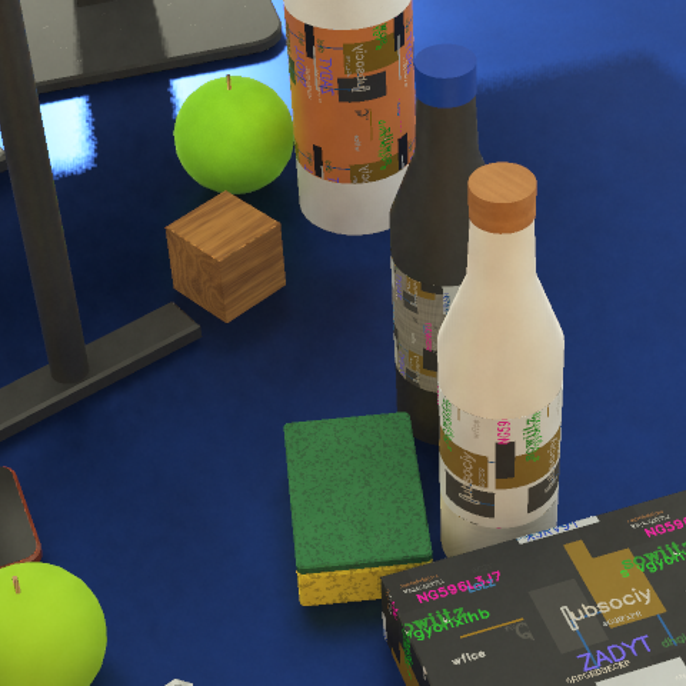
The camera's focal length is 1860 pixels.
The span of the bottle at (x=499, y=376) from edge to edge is 2.3 inches.
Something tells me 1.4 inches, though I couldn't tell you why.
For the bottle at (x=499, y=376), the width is 2.3 inches.
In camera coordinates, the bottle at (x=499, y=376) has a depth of 33.6 inches.
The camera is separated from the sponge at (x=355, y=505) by 37.3 inches.
